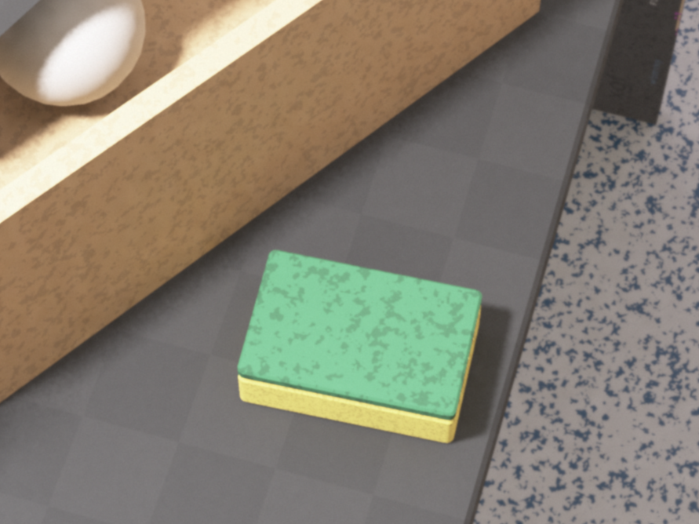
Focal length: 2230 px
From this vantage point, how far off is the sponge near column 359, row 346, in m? 0.859
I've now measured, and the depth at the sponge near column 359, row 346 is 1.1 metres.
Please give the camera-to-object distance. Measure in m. 1.1
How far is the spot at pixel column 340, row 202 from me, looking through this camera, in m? 1.18
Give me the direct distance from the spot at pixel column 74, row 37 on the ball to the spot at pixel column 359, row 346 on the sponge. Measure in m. 0.217
